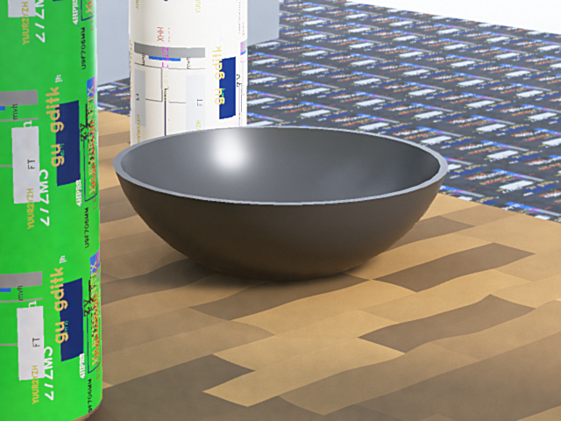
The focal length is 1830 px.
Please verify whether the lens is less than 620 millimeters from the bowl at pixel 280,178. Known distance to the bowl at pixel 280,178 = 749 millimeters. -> nope
